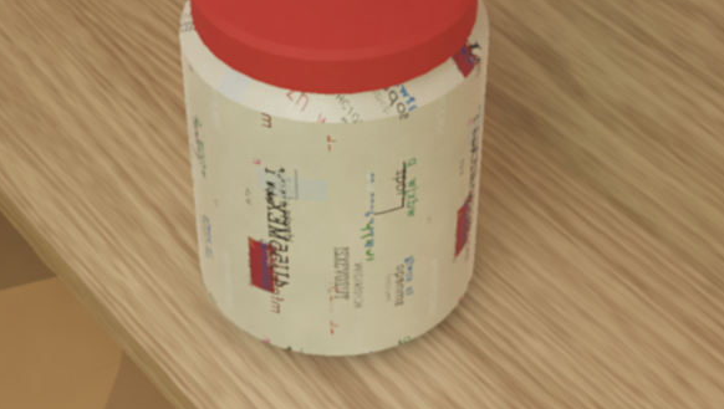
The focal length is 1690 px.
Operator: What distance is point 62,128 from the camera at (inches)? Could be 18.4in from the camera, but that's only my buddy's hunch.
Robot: Around 23.3in.
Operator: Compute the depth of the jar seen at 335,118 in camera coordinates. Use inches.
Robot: Roughly 17.5in from the viewpoint.
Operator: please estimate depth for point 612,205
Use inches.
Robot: Roughly 22.2in.
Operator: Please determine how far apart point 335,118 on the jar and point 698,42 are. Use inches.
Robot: About 4.7in apart.
